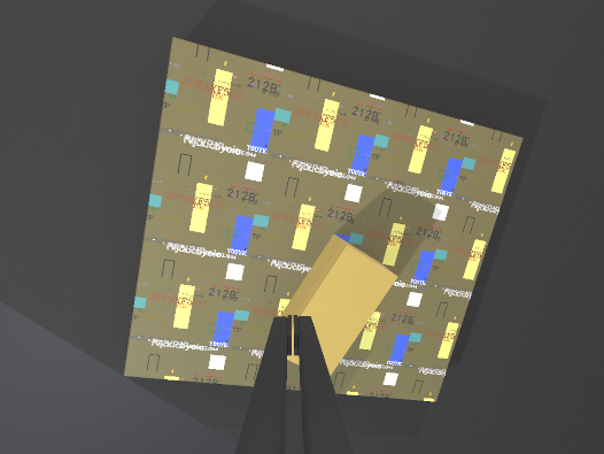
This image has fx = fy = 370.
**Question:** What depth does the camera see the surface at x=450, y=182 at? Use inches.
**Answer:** Estimated at 10 in.

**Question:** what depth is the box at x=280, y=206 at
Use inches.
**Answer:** I'd estimate 9.3 in.

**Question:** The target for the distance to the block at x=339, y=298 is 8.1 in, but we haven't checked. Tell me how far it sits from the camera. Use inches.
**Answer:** It's about 8.8 in away.

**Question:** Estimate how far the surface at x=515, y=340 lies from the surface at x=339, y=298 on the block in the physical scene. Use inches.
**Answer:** Estimated: 7.8 in.

